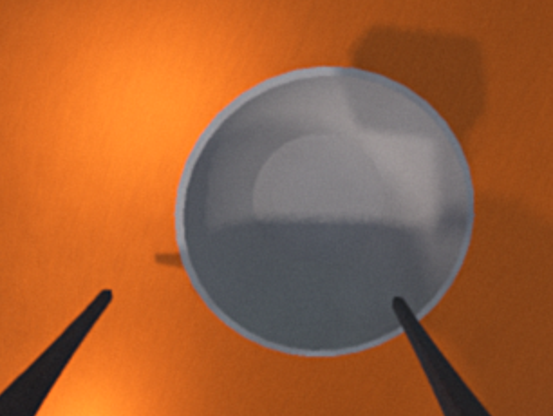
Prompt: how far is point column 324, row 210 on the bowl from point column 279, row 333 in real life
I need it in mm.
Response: That's roughly 56 mm.

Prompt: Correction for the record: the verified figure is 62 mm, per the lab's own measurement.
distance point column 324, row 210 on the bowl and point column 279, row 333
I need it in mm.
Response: It comes to 62 mm.

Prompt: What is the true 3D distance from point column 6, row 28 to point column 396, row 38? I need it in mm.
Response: Straight line: 201 mm.

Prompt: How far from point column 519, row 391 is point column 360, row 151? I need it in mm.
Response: It comes to 217 mm.

